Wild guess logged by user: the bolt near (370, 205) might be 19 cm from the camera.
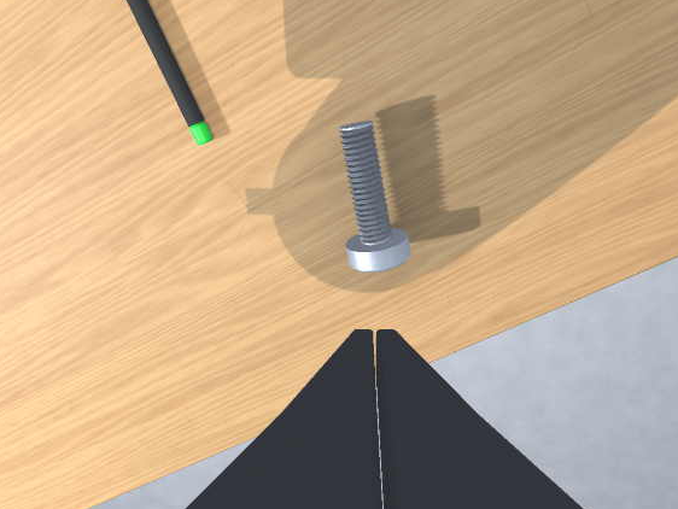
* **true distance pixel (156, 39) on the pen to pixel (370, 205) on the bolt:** 11.7 cm
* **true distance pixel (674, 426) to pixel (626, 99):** 151.6 cm
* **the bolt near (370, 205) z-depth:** 21.4 cm
